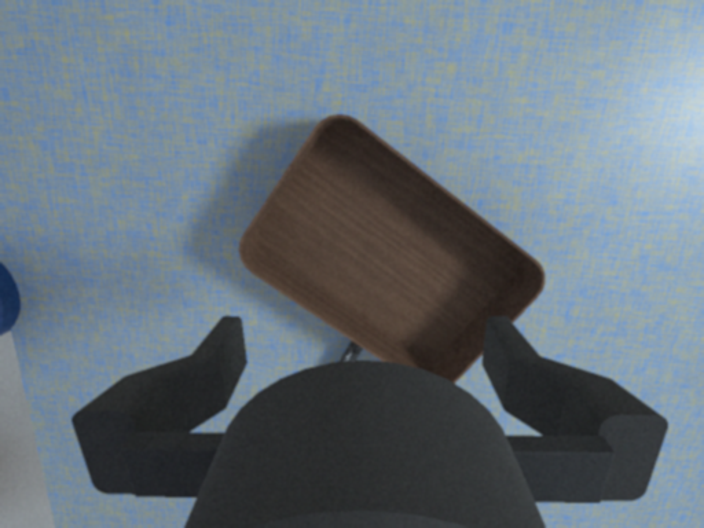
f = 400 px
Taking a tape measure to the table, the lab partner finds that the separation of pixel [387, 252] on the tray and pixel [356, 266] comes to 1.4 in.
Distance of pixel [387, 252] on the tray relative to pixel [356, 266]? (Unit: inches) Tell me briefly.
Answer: 1.4 in
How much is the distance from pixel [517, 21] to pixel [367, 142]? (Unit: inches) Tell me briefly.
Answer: 6.7 in
